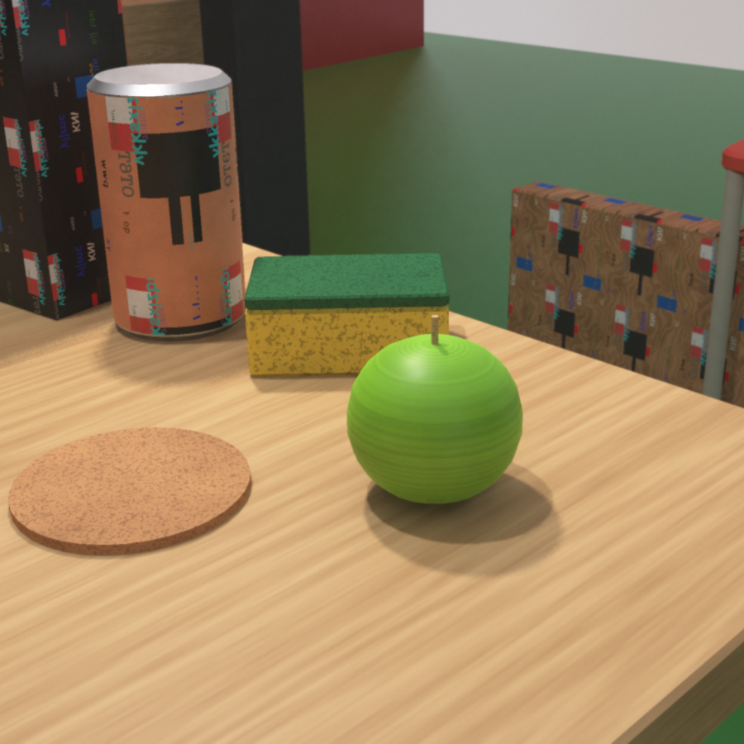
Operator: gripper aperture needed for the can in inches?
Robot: 2.5
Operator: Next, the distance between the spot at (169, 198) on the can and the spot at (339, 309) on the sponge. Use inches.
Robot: 3.8
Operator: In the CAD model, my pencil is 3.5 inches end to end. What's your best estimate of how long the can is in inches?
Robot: 5.1
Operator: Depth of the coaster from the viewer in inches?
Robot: 16.4
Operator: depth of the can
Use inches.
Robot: 20.7
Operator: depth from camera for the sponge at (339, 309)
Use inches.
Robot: 19.9
